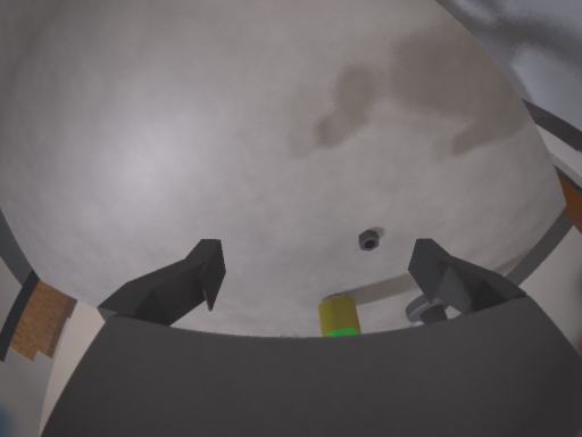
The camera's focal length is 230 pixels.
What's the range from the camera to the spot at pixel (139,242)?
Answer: 22.1 centimetres
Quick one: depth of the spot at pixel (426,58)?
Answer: 11.5 centimetres
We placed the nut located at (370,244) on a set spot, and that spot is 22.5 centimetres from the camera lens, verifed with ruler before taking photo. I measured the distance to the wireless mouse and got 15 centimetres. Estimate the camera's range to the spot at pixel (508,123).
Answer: 13.8 centimetres
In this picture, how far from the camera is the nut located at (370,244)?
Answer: 22.5 centimetres
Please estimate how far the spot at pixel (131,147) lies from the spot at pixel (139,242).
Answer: 11.9 centimetres
